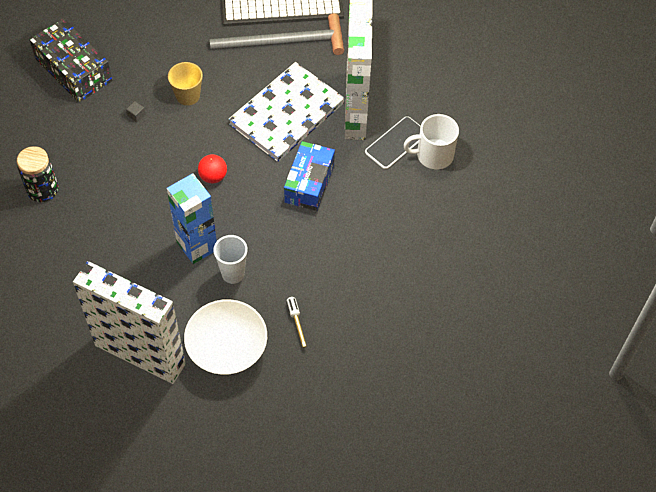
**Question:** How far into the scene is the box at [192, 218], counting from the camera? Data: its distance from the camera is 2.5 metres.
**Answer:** 2.5 metres

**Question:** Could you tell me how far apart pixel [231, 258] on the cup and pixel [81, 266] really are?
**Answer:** About 0.33 metres

